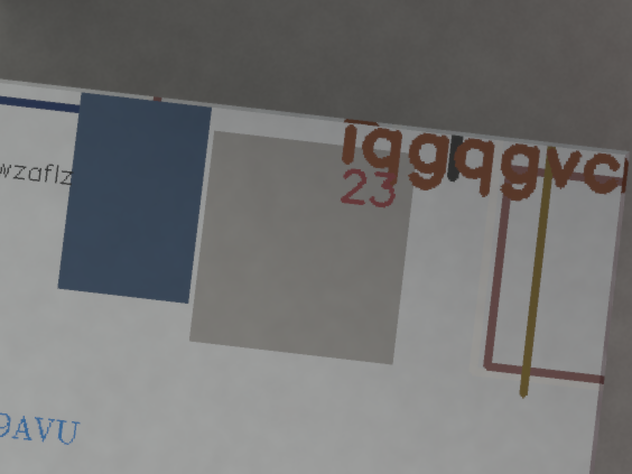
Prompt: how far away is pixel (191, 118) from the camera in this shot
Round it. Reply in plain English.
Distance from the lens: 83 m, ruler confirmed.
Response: I think there's been a mix-up: it looks like 83 centimetres, not 83 m.

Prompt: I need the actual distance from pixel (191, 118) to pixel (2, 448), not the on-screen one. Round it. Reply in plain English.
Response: The distance is about 7 centimetres.

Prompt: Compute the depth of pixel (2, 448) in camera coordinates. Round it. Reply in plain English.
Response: It's roughly 82 centimetres from the lens.

